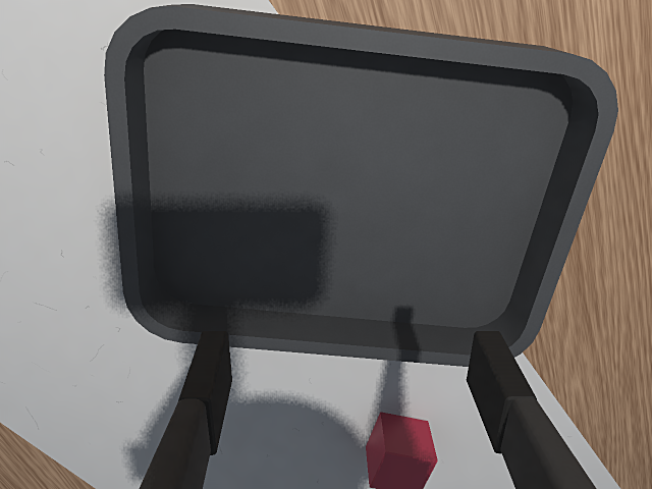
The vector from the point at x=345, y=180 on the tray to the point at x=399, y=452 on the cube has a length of 0.14 m.
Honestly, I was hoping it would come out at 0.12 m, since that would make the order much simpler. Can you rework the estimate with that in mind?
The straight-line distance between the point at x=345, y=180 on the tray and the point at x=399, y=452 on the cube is 0.14 m.
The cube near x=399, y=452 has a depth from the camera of 0.25 m.
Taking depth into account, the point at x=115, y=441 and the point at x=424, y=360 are 0.18 m apart.
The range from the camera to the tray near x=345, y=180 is 0.21 m.
